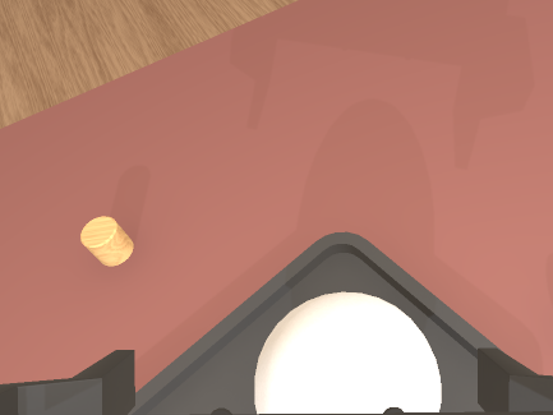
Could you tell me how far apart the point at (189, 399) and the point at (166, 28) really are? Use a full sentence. The vector from the point at (189, 399) to the point at (166, 28) has a length of 1.637 m.
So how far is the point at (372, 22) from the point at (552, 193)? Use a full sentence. The distance from the point at (372, 22) to the point at (552, 193) is 0.19 m.
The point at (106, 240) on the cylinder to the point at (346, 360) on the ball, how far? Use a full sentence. Between the point at (106, 240) on the cylinder and the point at (346, 360) on the ball, the distance is 0.157 m.
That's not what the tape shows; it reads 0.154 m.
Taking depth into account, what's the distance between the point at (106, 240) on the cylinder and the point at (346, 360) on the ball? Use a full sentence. The direct distance between the point at (106, 240) on the cylinder and the point at (346, 360) on the ball works out to 0.154 m.
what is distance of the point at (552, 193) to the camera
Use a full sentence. In camera coordinates, the point at (552, 193) has a depth of 0.237 m.
